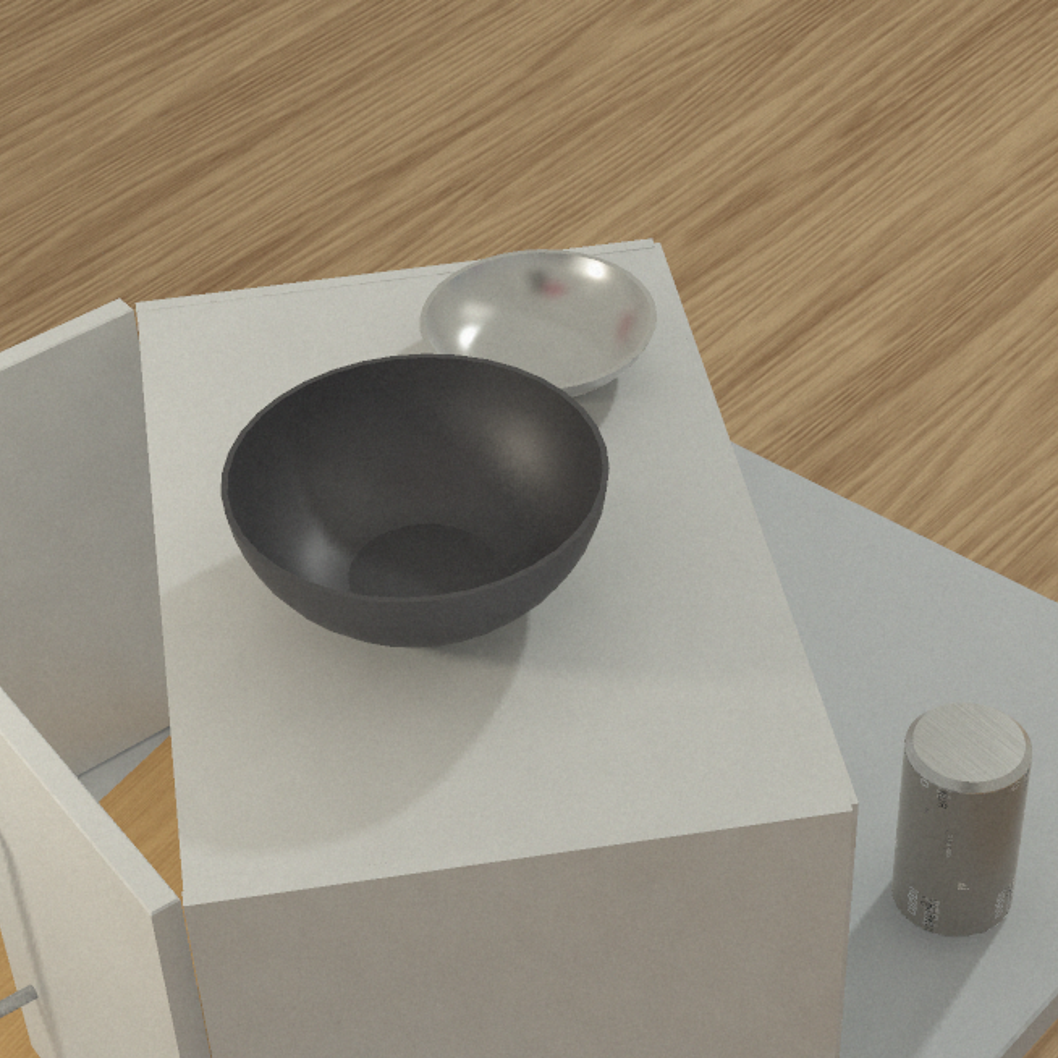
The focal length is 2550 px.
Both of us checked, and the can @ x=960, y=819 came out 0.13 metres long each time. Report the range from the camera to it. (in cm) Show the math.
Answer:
Real size = 13.0 cm, as given
Edge pixels: (947, 936), (973, 704)
Size in the image = √((973 - 947)² + (936 - 704)²) = 233 px
Distance = focal length · real size / size in the image = 2550 · 13.0 / 233 = 142.3 cm
